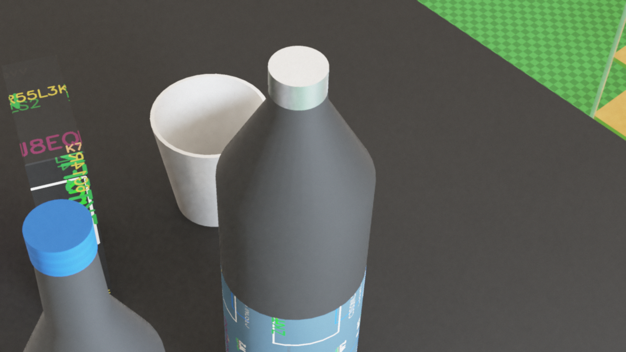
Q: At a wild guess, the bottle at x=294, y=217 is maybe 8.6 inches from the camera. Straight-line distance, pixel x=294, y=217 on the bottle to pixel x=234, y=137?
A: around 2.4 inches
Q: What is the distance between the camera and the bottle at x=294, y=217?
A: around 20.8 inches
